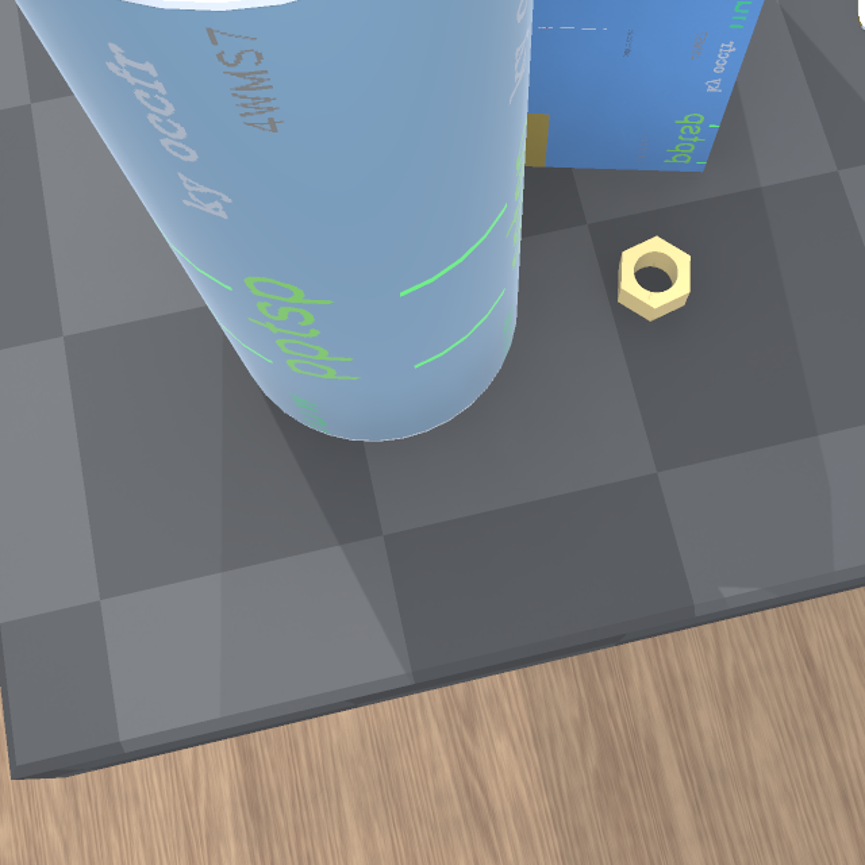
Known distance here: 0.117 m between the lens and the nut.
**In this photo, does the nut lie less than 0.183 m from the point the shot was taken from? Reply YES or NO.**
YES

